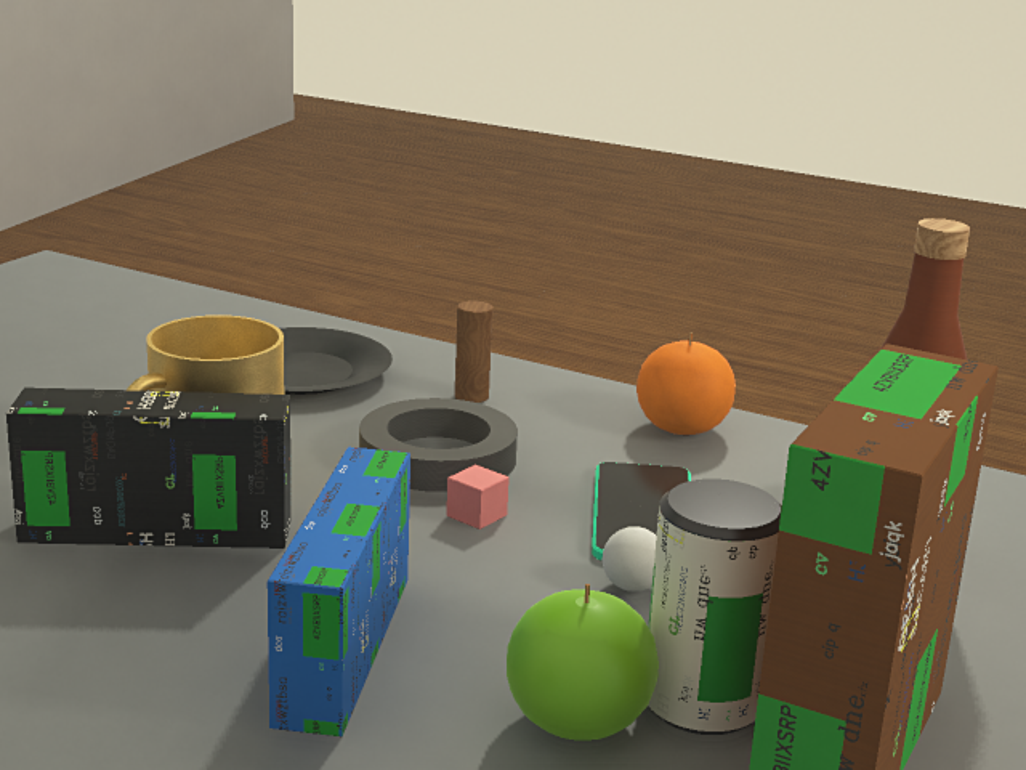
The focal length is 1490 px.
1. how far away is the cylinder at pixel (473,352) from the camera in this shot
1.184 m.
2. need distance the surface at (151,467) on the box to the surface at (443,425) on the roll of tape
0.264 m.
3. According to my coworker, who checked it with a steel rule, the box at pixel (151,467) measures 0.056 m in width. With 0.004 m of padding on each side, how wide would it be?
0.064 m.
